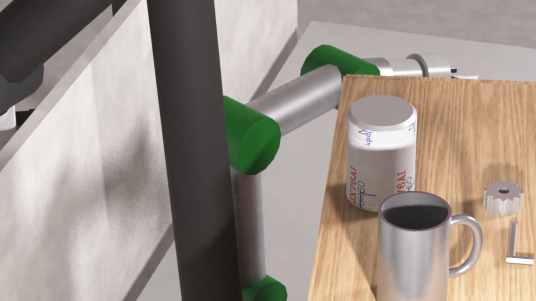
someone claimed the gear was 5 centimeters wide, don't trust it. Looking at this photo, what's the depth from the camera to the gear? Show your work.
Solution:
True size ≈ 4.2 cm
Edges: (483, 197), (523, 199)
Size in the image = √((523 - 483)² + (199 - 197)²) = 40 px
Focal length ≈ 1670 px
Depth = focal length × true size / size in the image = 1670 × 4.2 / 40 = 175.3 cm
